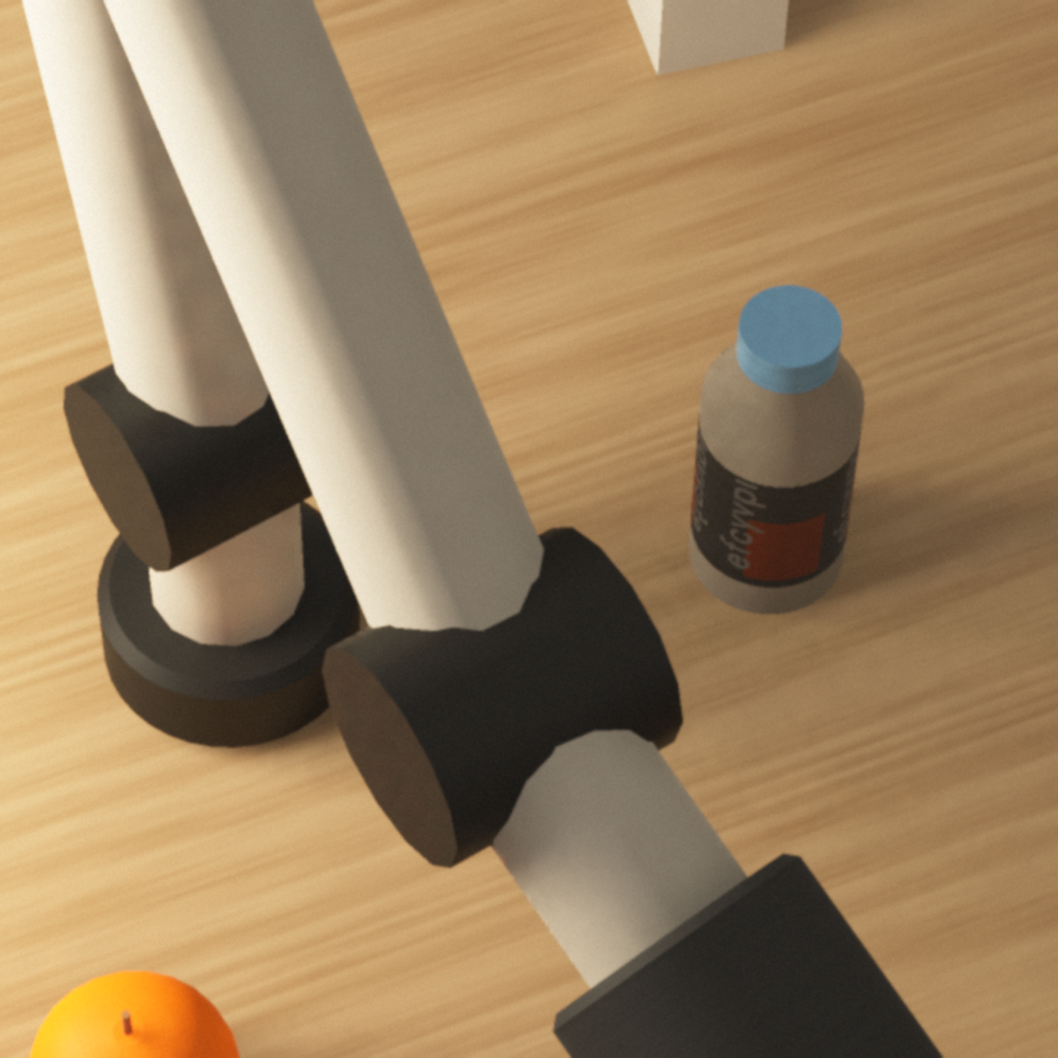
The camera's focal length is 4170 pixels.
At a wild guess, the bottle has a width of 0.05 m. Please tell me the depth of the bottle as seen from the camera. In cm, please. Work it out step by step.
Actual size ≈ 4.7 cm
Opposite edges: (697, 441), (857, 458)
Apparent size = √((857 - 697)² + (458 - 441)²) = 161 px
Depth = focal length × actual size / apparent size = 4170 × 4.7 / 161 = 121.7 cm
